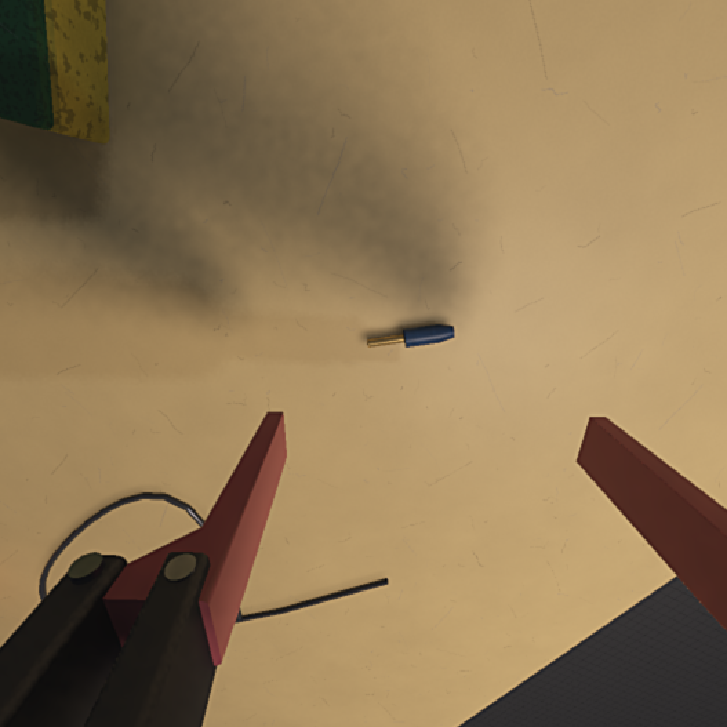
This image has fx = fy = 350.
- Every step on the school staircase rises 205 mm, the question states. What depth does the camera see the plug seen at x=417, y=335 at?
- Around 164 mm
